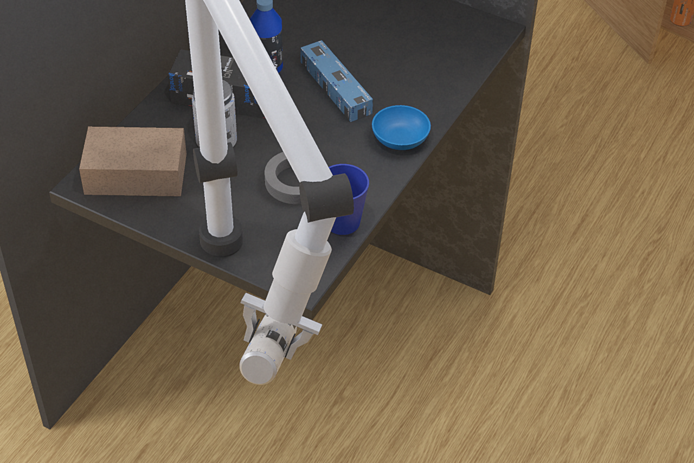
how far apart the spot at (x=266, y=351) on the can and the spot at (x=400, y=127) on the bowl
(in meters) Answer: about 0.77 metres
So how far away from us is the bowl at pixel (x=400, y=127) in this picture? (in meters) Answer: about 2.43 metres
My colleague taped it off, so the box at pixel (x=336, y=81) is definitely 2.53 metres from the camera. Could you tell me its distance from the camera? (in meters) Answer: 2.53 metres
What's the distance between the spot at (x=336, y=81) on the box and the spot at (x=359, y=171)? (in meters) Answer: about 0.32 metres
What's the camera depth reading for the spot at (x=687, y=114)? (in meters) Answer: about 3.85 metres
